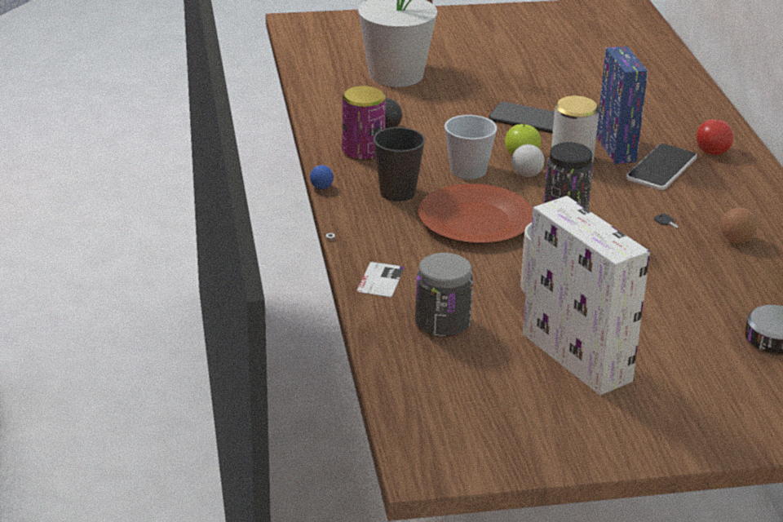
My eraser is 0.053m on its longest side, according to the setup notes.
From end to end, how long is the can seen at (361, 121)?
Approximately 0.13m
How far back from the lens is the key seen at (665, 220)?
Approximately 2.49m
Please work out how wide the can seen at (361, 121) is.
Approximately 0.07m
